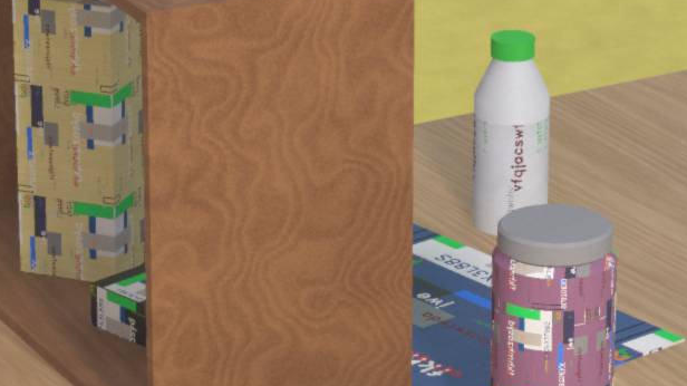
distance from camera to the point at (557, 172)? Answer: 2.66 m
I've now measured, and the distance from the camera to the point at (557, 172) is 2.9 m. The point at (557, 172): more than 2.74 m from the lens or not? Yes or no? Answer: yes
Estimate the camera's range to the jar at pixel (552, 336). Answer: 2.36 m
